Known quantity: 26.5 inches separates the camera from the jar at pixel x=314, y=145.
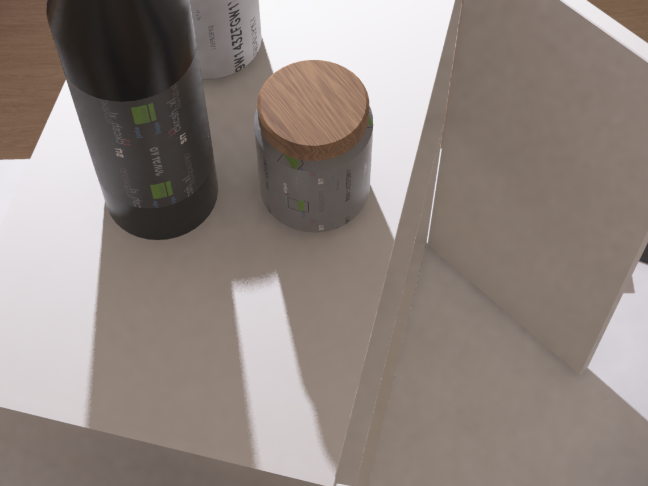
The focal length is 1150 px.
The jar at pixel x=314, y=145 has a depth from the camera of 26.5 inches.
